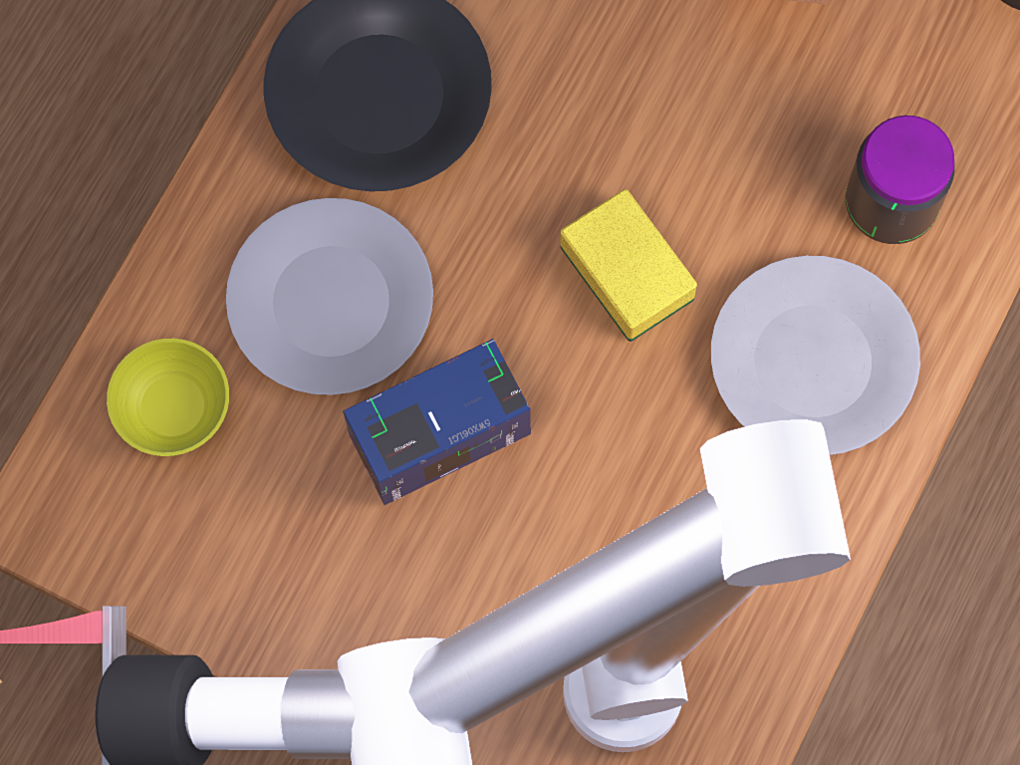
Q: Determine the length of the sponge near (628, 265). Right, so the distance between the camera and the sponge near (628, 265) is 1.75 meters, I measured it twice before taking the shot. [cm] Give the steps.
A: Distance = 175.0 cm (as stated)
Edges: (589, 211), (666, 318)
Span in the image = √((666 − 589)² + (318 − 211)²) = 132 px
Focal length ≈ 2510 px
Physical span = distance × span in the image / focal length = 175.0 × 132 / 2510 = 9.2 cm
